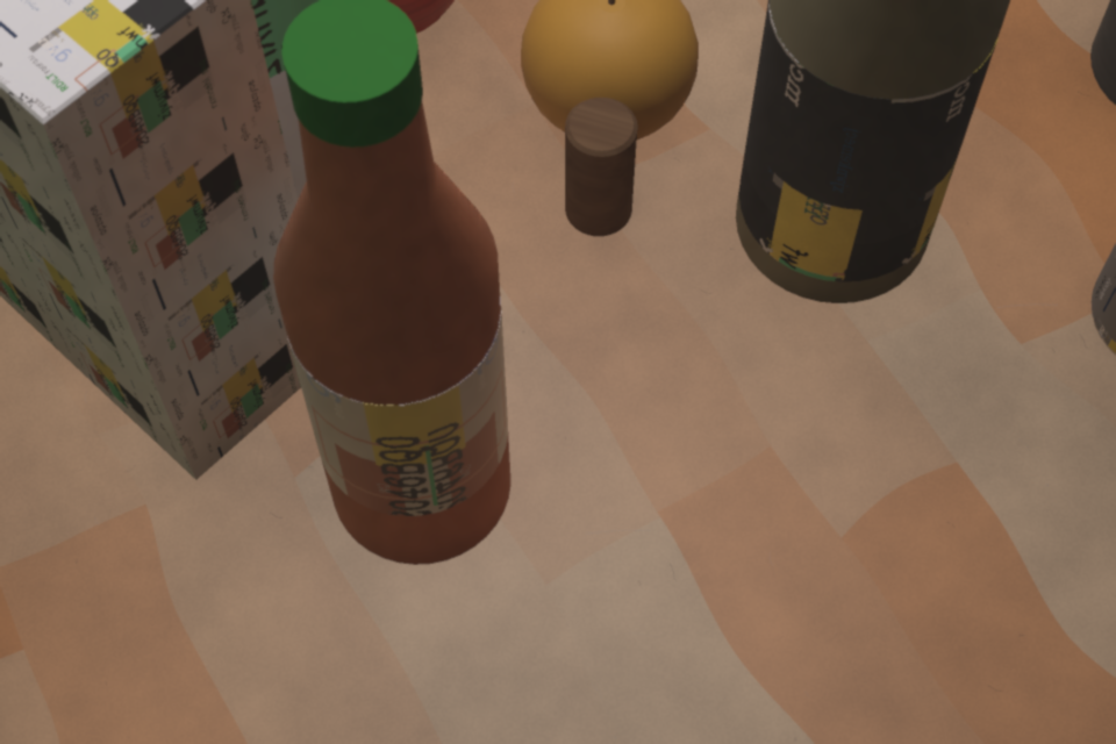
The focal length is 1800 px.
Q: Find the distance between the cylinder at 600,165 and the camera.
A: about 60.6 cm
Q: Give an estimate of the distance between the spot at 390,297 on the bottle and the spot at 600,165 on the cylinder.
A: about 17.2 cm
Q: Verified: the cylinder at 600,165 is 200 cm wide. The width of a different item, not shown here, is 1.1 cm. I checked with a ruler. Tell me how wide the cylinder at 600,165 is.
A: 200 cm can't be right. It looks like about 2.3 cm.
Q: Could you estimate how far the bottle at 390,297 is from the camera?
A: about 45.1 cm
